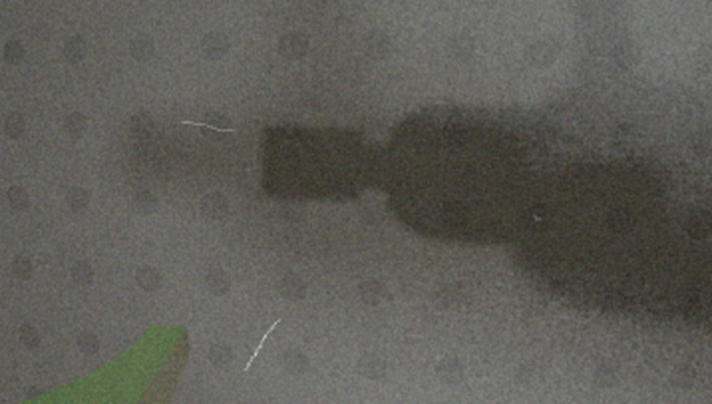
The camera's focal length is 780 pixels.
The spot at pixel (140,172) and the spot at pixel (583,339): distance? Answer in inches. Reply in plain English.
Around 6 in, point to point.
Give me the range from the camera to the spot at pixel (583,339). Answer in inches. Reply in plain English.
9.2 in, roughly.
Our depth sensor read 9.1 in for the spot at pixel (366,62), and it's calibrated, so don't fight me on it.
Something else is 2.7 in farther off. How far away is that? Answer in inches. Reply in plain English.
That would be 11.8 in.
